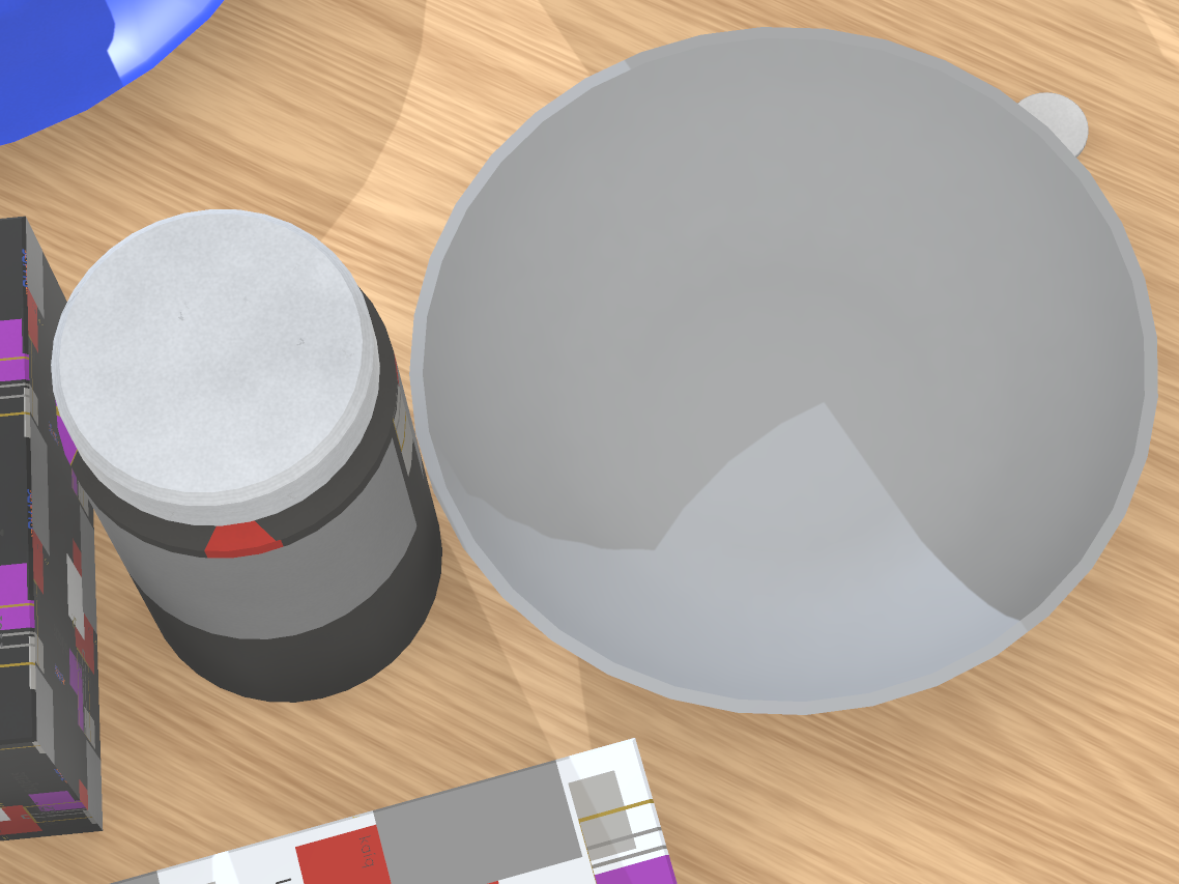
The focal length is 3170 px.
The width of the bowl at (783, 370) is 17 cm.
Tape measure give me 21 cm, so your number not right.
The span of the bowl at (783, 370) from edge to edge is 21 cm.
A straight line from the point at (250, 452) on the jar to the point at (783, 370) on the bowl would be 22 cm long.
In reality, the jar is 8 cm wide.
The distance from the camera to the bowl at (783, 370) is 94 cm.
